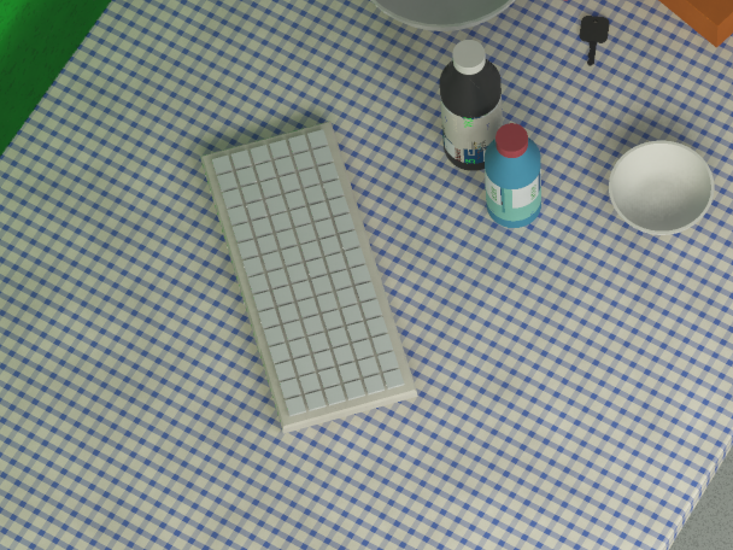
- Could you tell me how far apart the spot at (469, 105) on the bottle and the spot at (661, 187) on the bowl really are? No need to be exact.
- Around 0.2 metres
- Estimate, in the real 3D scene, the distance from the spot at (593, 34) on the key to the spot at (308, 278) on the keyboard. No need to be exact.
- Around 0.4 metres
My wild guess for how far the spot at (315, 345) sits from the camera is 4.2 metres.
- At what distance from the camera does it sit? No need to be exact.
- Around 4 metres
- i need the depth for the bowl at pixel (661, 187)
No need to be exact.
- Around 4.1 metres
